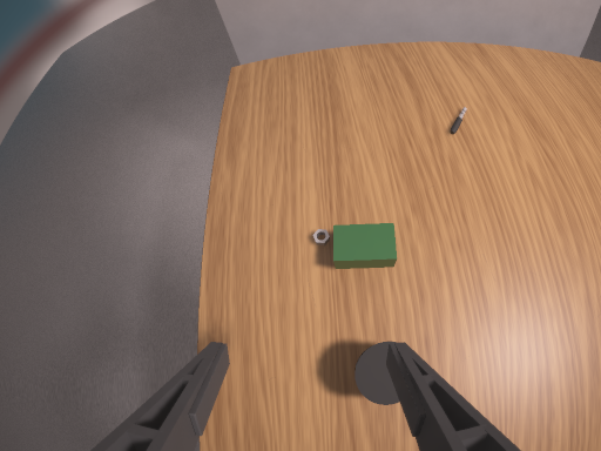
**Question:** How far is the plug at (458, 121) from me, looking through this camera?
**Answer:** 0.357 metres

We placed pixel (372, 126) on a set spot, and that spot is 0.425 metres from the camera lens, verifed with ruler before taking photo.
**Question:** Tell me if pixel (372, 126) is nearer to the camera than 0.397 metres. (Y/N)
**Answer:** N

